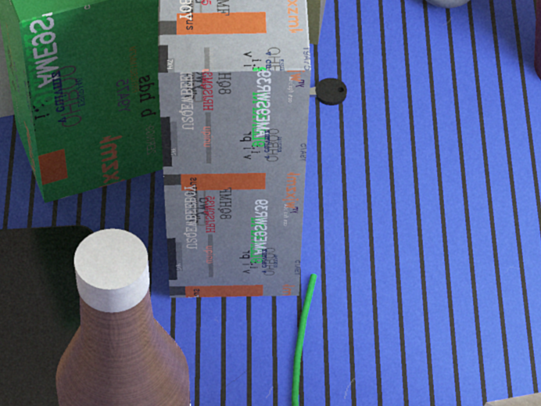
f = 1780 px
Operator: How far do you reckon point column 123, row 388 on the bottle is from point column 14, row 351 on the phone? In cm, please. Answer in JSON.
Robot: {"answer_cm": 20.5}
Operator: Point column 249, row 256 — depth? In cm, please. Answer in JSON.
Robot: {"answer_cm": 96}
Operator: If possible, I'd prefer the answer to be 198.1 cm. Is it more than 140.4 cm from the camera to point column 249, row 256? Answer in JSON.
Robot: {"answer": false}
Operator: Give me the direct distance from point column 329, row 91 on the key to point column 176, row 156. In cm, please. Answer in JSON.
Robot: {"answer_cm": 21.1}
